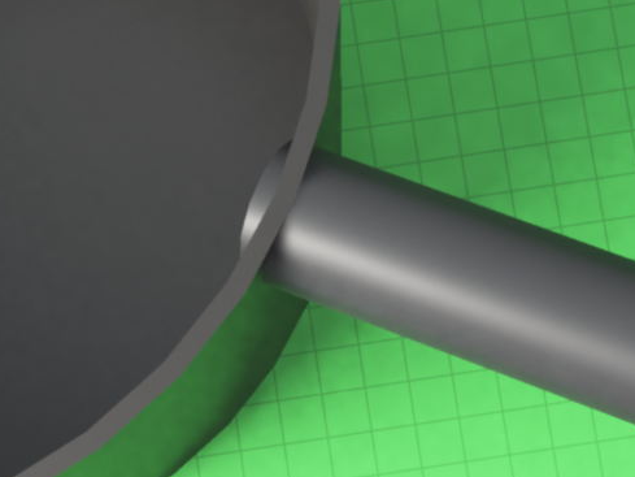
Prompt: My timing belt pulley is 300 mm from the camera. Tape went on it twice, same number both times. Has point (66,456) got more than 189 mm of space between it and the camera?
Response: Yes.

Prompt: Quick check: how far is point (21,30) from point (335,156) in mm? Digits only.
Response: 117

